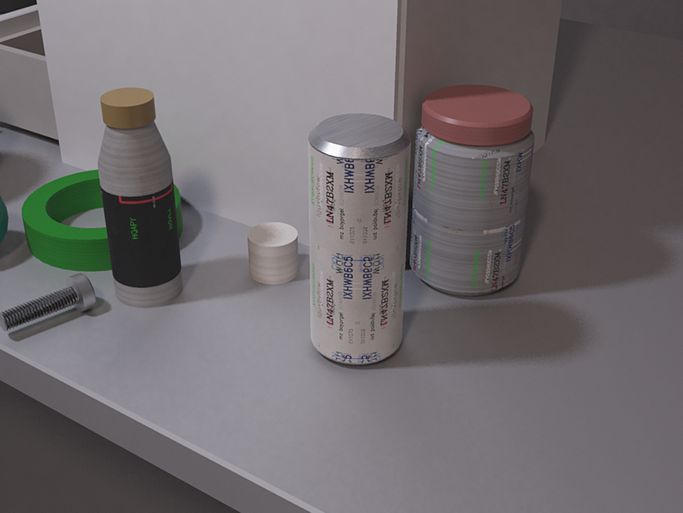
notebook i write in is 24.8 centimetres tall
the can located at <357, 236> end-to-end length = 13.9 centimetres.
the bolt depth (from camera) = 56.3 centimetres.
